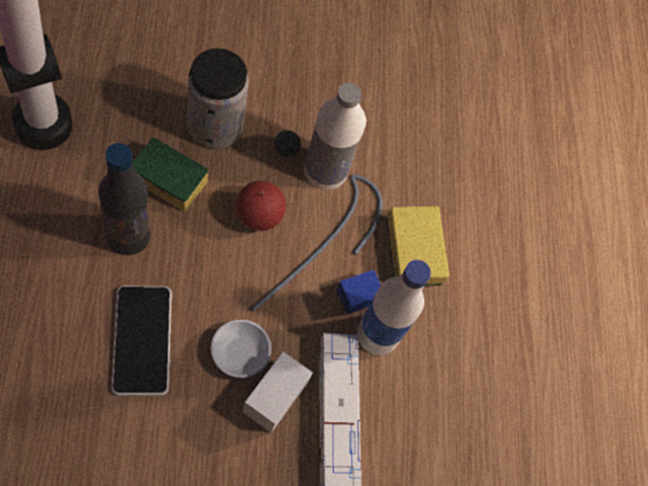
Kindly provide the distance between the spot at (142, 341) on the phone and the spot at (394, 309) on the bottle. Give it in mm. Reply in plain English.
They're about 339 millimeters apart.
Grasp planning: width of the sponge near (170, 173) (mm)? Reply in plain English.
Roughly 68 millimeters.
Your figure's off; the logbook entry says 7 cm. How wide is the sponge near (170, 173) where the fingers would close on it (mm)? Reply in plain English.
70 millimeters
